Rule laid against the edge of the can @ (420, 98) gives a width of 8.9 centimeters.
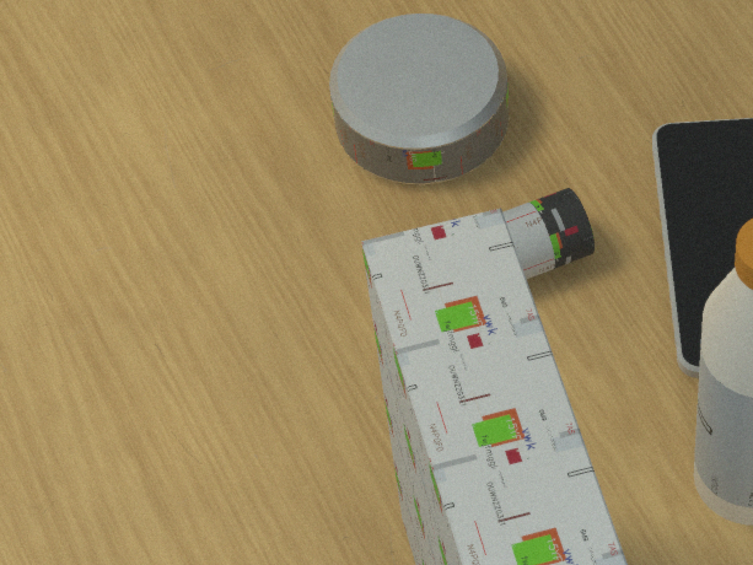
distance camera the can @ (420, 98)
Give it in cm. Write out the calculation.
Real size = 8.9 cm (as stated)
Edge pixels: (331, 103), (508, 93)
Size in the image = √((508 − 331)² + (103 − 93)²) = 177 px
Focal length ≈ 2360 px
Distance from the camera = focal length × real size / size in the image = 2360 × 8.9 / 177 = 118.7 cm
